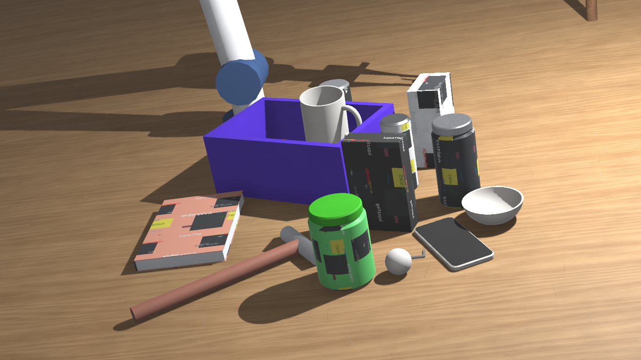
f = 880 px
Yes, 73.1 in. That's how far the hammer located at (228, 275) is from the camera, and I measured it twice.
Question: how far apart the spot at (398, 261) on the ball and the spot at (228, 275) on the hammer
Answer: 14.3 in

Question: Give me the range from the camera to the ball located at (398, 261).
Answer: The camera is 69.4 in from the ball located at (398, 261).

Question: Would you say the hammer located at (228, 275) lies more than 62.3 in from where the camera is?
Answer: yes

